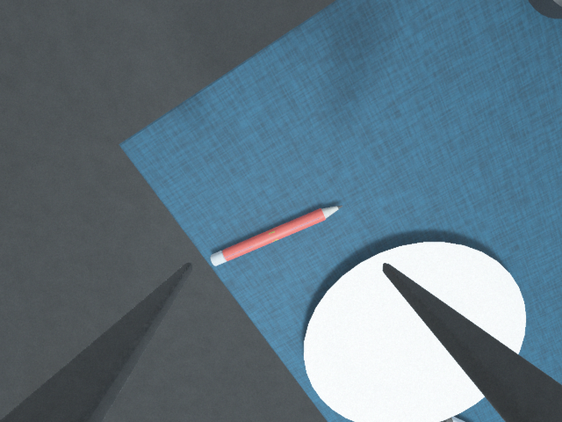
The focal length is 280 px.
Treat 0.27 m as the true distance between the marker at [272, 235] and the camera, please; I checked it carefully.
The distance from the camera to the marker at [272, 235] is 0.27 m.
